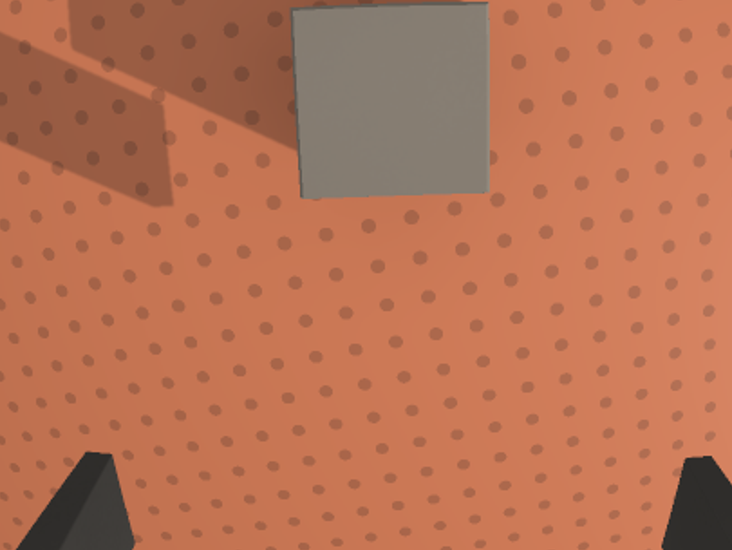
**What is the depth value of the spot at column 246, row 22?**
137 millimeters

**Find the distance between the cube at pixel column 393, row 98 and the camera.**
111 millimeters

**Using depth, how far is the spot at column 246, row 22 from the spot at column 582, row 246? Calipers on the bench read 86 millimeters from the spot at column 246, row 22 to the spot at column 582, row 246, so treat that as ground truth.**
86 millimeters

